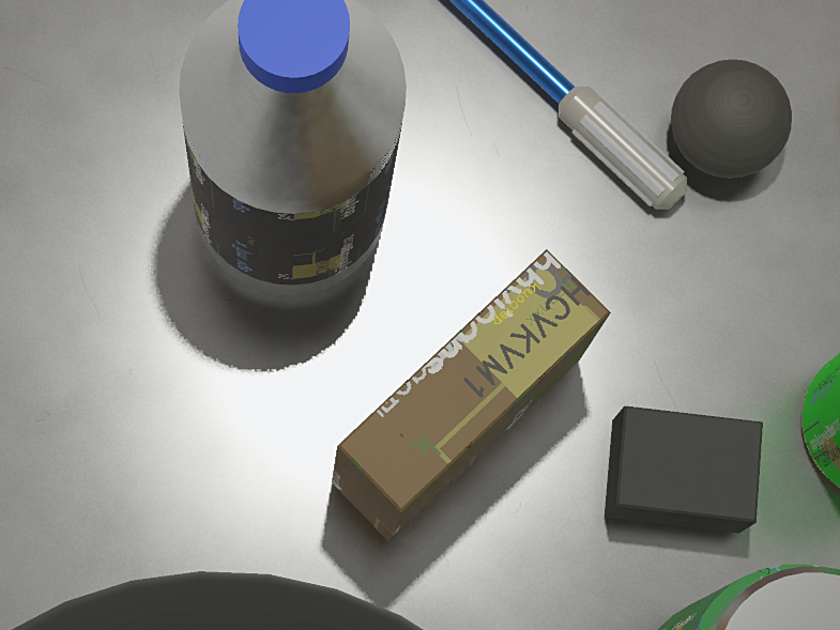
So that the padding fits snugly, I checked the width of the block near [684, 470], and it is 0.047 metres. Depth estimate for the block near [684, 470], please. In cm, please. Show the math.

Physical size = 4.7 cm (from the question)
Edge pixels: (609, 460), (758, 478)
Size in pixels = √((758 - 609)² + (478 - 460)²) = 150 px
Focal length ≈ 2200 px
Distance = focal length · physical size / size in pixels = 2200 · 4.7 / 150 = 68.9 cm
